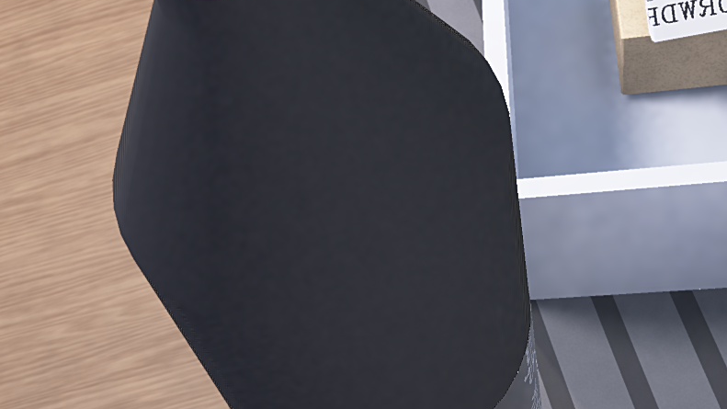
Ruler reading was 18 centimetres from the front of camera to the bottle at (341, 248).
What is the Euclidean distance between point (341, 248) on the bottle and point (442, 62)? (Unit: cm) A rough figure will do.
3 centimetres.

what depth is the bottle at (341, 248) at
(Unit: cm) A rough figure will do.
18 centimetres.

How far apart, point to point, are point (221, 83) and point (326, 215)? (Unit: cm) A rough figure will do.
3 centimetres.

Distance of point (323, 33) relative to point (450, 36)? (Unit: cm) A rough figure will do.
4 centimetres.

